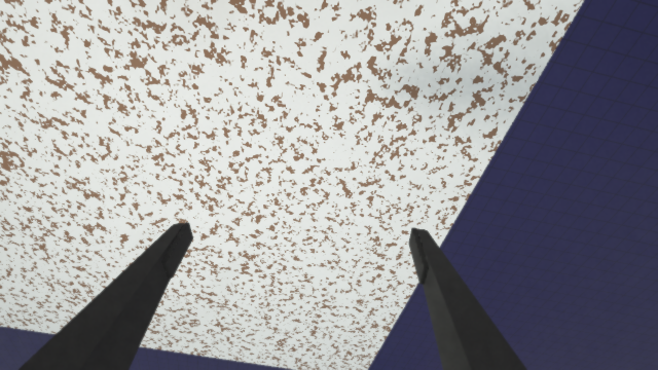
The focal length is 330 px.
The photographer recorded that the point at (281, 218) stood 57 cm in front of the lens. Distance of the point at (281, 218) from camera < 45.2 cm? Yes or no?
no
